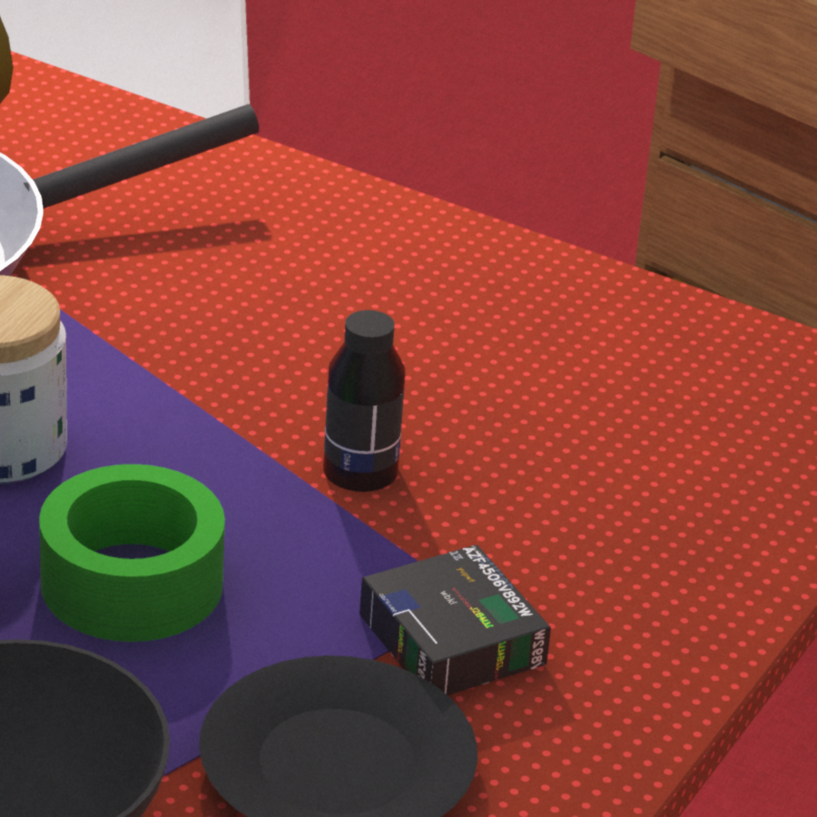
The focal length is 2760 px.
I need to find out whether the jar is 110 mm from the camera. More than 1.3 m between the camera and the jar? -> yes
